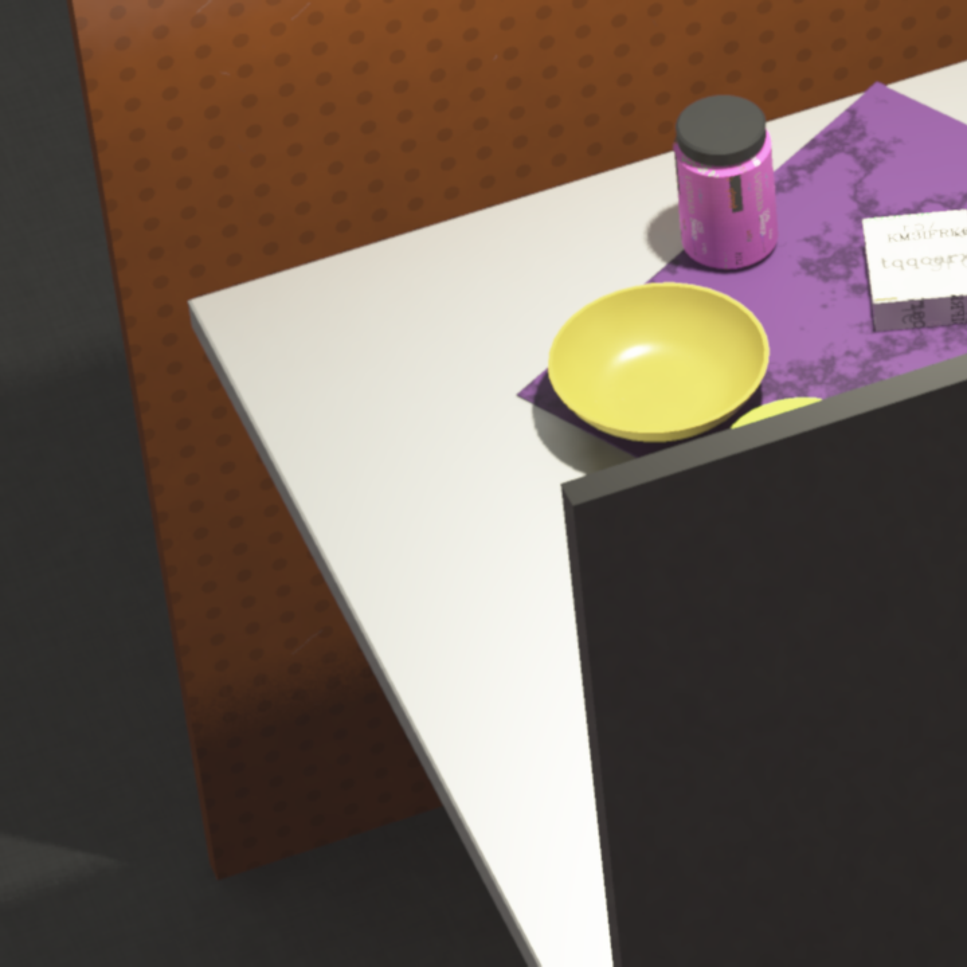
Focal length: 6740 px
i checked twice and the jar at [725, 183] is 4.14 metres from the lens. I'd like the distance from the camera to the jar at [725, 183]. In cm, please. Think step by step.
Distance = 414.0 cm (from the question)
There's nothing to calculate: the depth is 414.0 cm.
